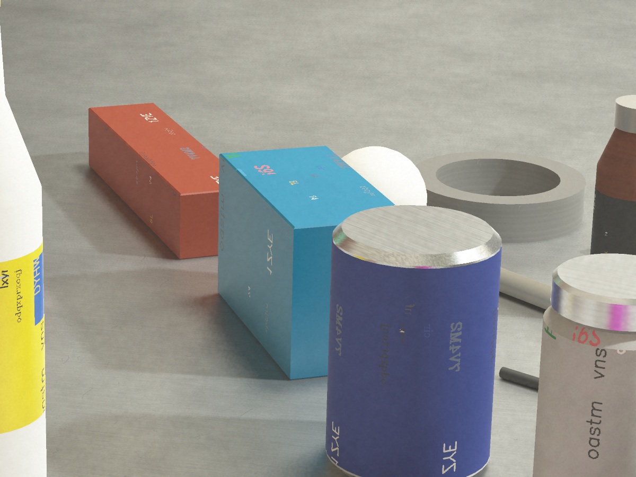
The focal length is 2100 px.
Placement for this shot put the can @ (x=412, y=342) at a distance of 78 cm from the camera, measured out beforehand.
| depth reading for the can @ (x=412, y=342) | 78 cm. |
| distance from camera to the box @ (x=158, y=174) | 106.3 cm. |
